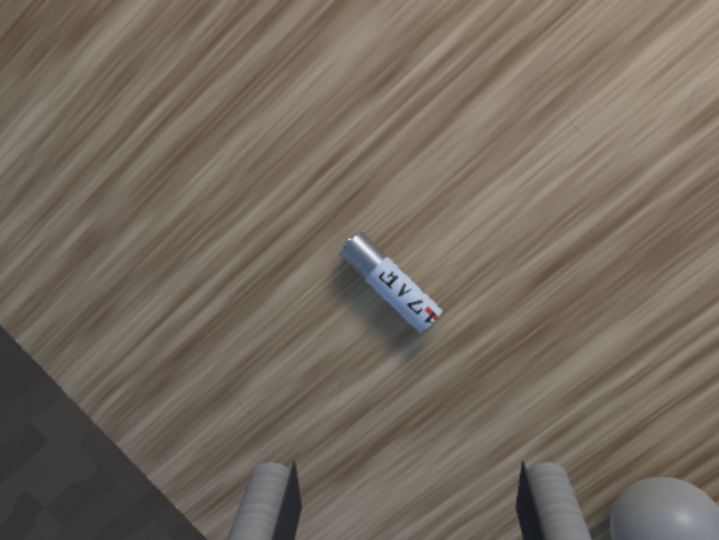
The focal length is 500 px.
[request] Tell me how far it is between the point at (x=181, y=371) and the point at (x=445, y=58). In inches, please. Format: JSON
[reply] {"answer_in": 7.3}
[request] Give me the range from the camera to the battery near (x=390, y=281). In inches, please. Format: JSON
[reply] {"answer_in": 8.5}
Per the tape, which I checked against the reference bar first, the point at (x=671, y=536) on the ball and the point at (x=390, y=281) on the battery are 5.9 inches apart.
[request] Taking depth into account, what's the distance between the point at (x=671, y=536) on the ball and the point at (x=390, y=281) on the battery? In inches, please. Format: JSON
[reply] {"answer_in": 5.9}
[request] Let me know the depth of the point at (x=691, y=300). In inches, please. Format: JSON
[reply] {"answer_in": 8.2}
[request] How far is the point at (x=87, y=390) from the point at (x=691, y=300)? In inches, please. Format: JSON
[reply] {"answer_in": 11.3}
